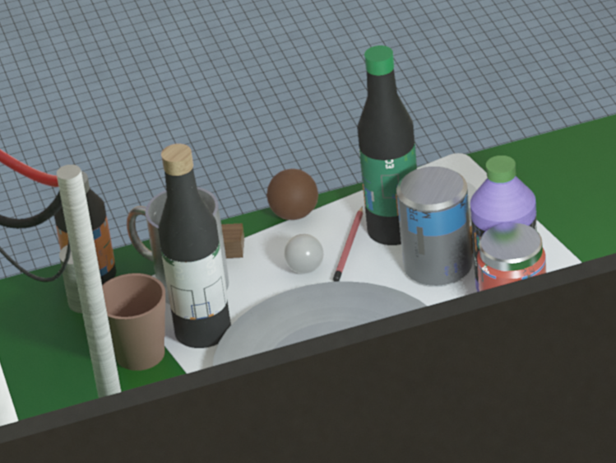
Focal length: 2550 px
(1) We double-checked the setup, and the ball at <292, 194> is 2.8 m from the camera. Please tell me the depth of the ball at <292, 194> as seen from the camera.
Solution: 2.8 m.
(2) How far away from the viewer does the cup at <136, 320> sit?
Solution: 2.61 m.
